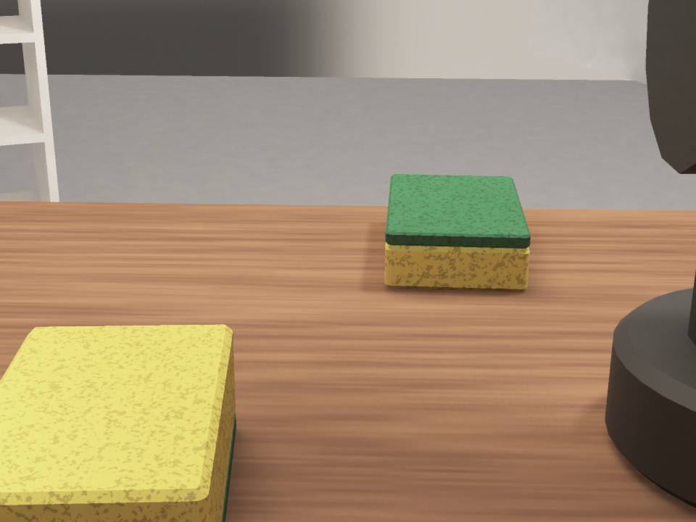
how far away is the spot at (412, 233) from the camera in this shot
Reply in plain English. I'd estimate 0.434 m.
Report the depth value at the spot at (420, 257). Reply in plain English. I'd estimate 0.437 m.
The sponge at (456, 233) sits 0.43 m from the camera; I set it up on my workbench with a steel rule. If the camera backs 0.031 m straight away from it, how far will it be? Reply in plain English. It works out to 0.461 m.
